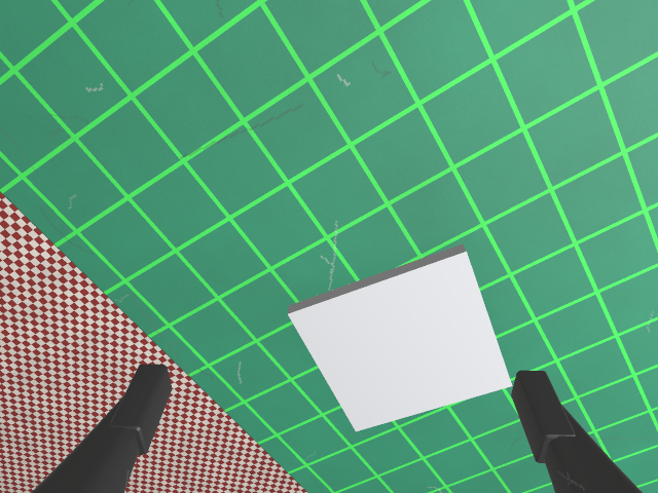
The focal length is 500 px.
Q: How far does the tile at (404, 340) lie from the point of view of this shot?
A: 190 mm from the camera.
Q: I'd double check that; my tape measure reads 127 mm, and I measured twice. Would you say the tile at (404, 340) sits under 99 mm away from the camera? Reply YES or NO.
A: NO.
